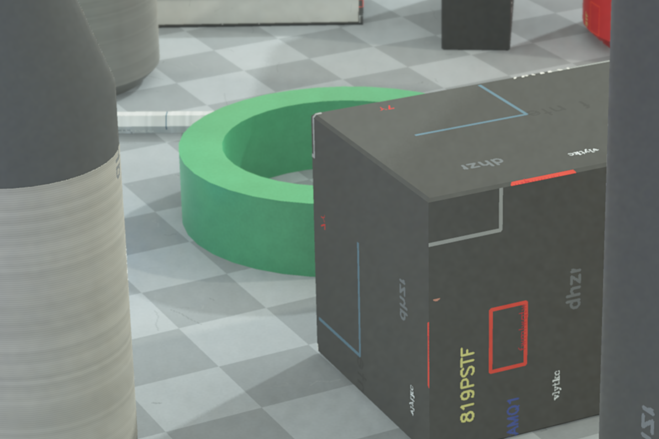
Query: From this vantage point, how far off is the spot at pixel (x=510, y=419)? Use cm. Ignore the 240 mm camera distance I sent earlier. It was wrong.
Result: 57.5
